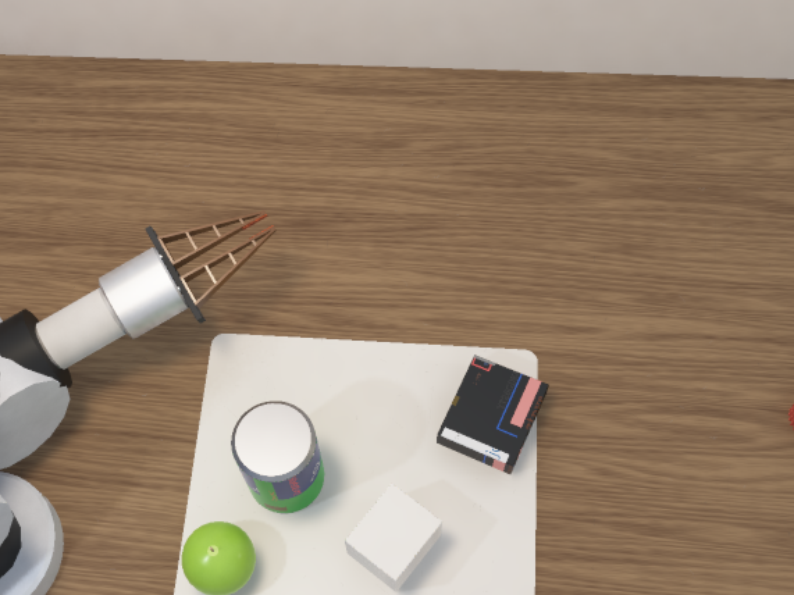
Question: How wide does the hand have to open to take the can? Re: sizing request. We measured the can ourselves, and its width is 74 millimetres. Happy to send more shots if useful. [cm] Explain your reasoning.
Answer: Actual size = 7.4 cm (given)
No estimate is needed, so the answer is 7.4 cm.
